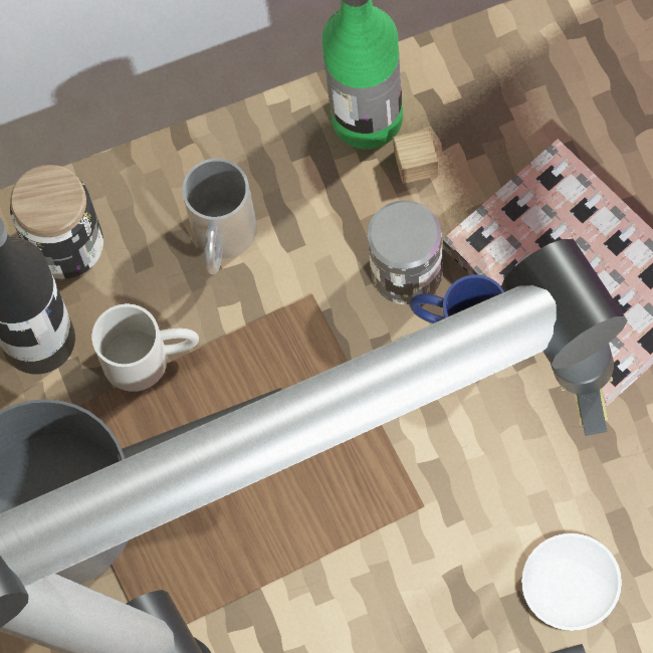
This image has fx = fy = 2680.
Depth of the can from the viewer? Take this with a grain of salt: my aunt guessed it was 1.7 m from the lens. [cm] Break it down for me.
Actual size: about 7.2 cm
Endpoints: (369, 253), (441, 250)
Size in pixels = sqrt((441 - 369)^2 + (253 - 250)^2) = 72 px
Distance from the camera = focal length * actual size / size in pixels = 2680 * 7.2 / 72 = 268.0 cm
